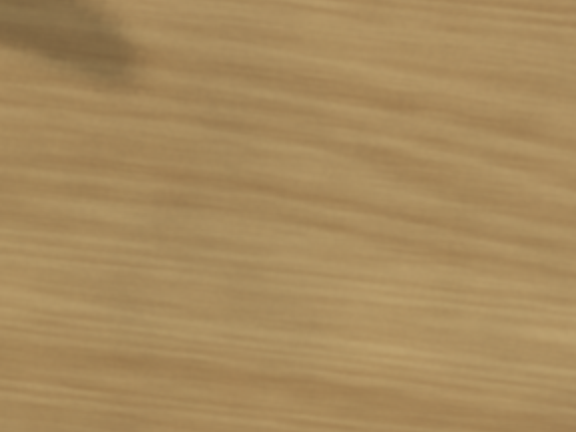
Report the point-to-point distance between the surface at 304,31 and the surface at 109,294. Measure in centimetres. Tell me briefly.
5.4 cm
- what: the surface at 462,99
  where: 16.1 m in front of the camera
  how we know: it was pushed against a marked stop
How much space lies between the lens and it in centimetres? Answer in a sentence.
Roughly 16.1 cm. The 16.1 m figure must have the wrong number or unit.
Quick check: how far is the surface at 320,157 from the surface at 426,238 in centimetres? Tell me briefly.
Close to 2.2 cm.
